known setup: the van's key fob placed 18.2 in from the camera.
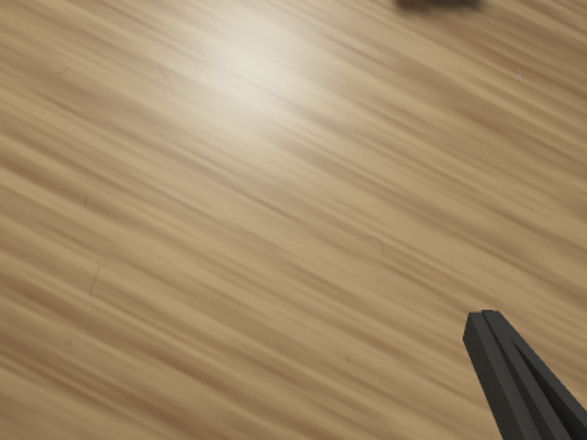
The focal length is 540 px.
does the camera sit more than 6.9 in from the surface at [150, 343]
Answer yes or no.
Yes.

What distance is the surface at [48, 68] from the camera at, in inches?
9.1 in.

